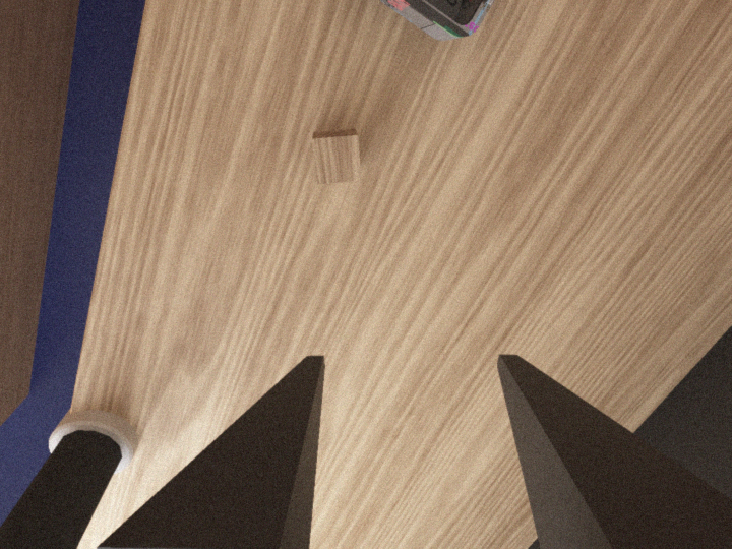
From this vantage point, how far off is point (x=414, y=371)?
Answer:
502 mm
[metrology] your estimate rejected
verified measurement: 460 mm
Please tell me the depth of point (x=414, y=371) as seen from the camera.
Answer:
460 mm
